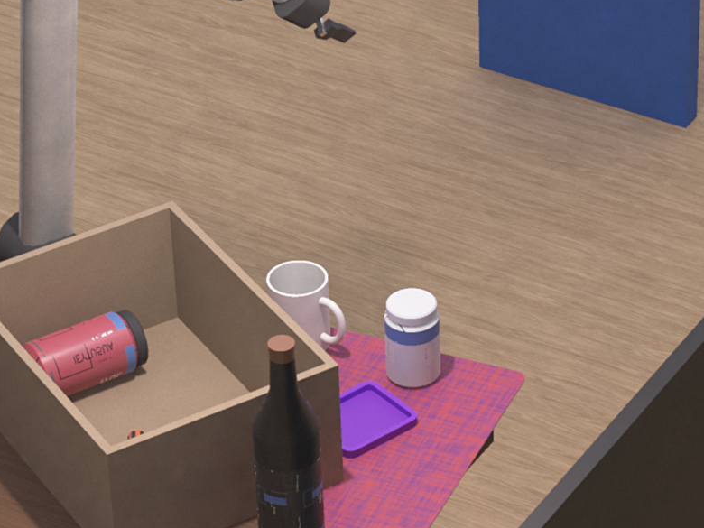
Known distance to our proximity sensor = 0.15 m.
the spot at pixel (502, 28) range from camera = 6.13 m.
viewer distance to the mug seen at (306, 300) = 4.18 m.
